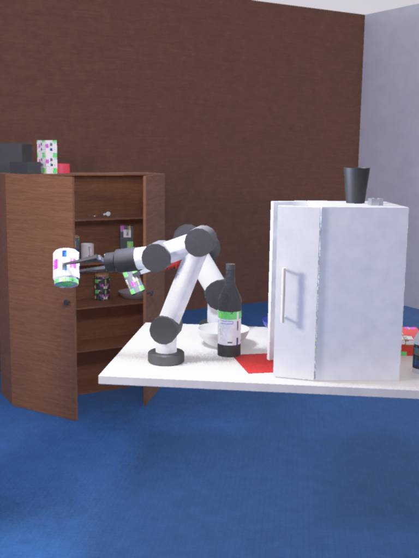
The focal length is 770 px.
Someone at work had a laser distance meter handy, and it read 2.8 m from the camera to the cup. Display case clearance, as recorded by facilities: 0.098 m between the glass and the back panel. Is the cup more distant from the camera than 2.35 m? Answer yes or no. Yes.
